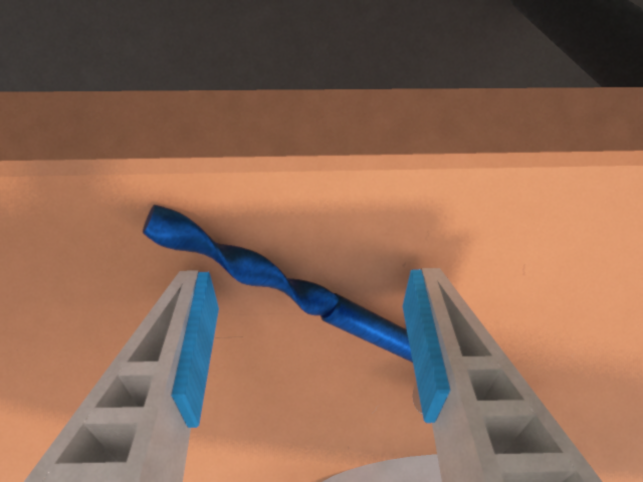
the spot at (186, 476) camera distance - 193 millimeters
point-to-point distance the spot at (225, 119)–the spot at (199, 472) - 163 millimeters
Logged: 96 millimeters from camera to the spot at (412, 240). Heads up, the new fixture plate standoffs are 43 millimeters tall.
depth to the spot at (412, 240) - 96 millimeters
